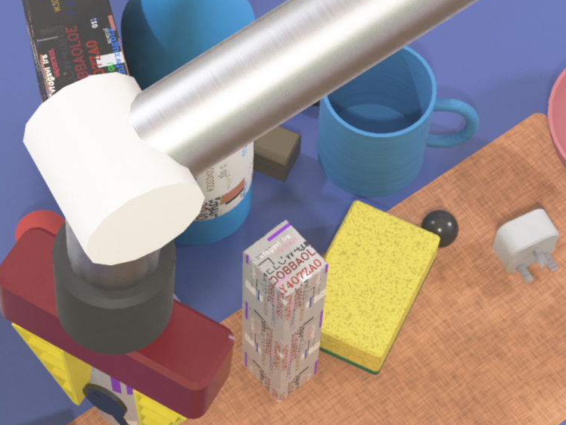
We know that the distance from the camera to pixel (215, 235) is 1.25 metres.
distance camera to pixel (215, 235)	1.25 metres.
